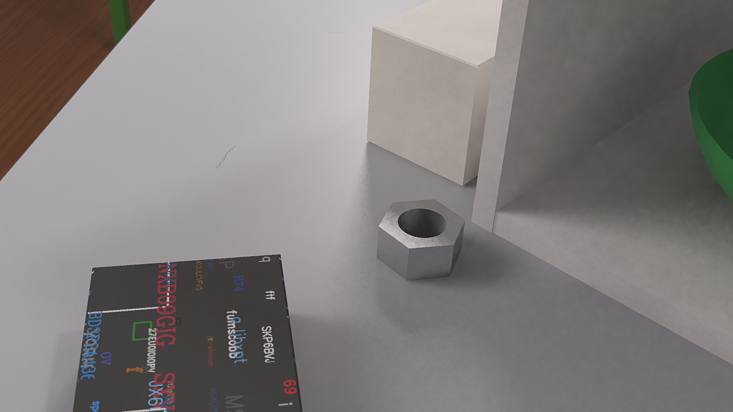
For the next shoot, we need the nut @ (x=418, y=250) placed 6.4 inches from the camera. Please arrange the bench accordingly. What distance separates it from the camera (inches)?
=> 13.5
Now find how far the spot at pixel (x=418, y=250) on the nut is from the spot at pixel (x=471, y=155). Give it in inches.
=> 3.1
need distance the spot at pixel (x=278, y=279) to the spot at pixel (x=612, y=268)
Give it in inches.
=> 5.4
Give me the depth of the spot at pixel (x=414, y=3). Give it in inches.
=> 23.3
